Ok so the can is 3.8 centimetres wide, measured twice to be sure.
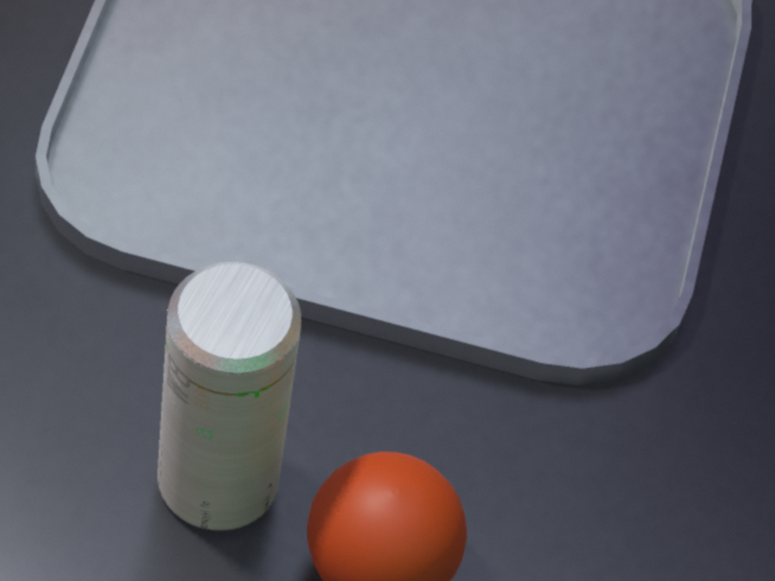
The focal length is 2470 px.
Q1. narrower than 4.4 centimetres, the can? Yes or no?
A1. Yes

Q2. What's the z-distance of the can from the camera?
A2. 72.4 centimetres

